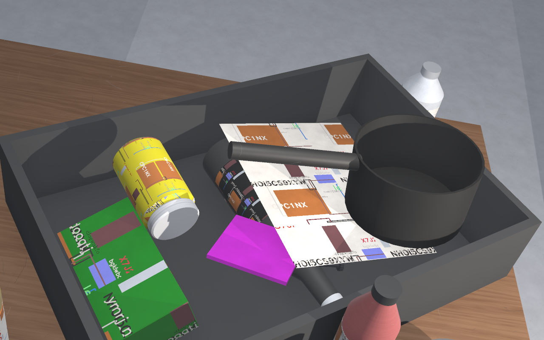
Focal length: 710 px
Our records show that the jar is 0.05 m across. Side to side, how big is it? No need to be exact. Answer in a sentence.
It's 0.05 m.

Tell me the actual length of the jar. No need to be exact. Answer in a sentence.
It's 0.1 m long.

